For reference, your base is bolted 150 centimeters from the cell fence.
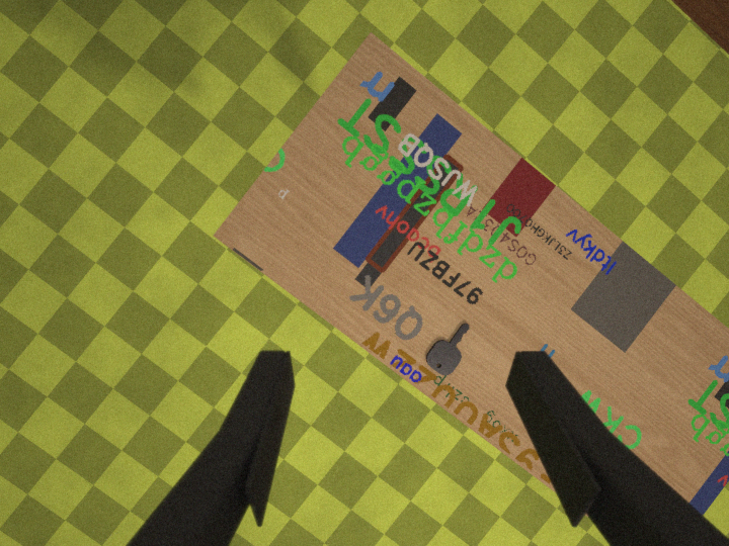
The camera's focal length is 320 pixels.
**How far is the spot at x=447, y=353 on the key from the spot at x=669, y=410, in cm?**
Around 20.5 centimeters

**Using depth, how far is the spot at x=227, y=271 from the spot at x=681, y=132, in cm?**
Around 39.5 centimeters

